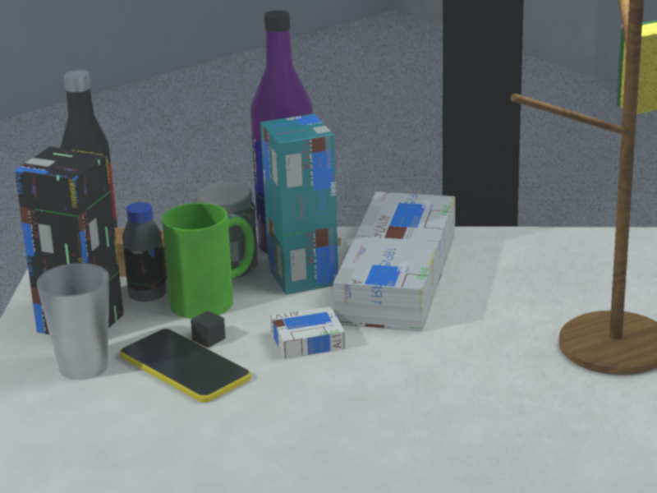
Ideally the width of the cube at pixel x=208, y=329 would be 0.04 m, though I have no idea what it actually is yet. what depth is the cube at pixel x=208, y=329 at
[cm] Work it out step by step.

True size ~ 3.7 cm
Edges: (192, 330), (224, 327)
Apparent size = sqrt((224 - 192)**2 + (330 - 327)**2) = 32 px
Focal length ~ 1500 px
Distance from the camera = focal length * true size / apparent size = 1500 * 3.7 / 32 = 173.4 cm
